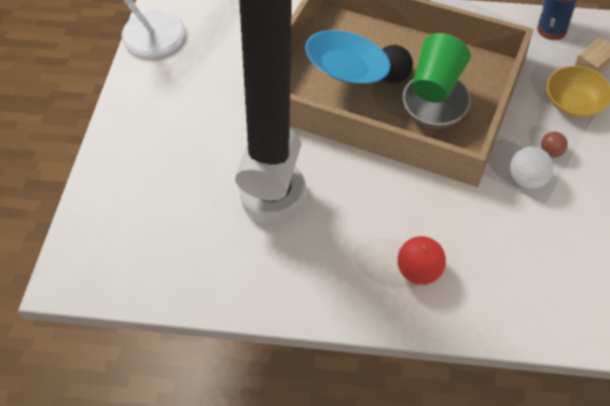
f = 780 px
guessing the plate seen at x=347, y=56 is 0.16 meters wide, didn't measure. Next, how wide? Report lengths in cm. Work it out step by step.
Distance ≈ 129.8 cm
Opposite edges: (306, 43), (388, 70)
Size in the image = √((388 − 306)² + (70 − 43)²) = 86 px
True size = distance × size in the image ÷ focal length = 129.8 × 86 ÷ 780 = 14.3 cm
